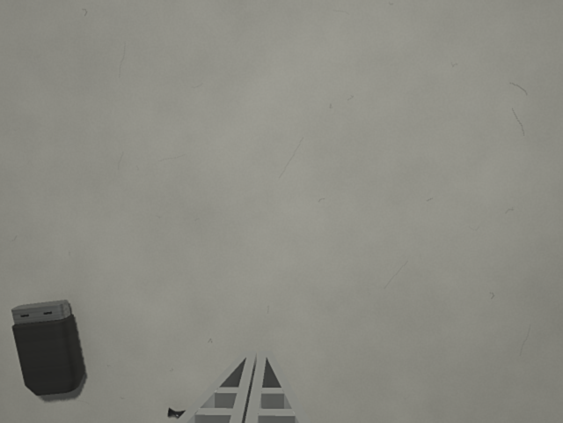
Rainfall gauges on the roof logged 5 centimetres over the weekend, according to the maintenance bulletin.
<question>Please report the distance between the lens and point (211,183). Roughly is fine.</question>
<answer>approximately 20 centimetres</answer>
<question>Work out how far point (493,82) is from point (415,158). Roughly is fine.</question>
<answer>approximately 5 centimetres</answer>
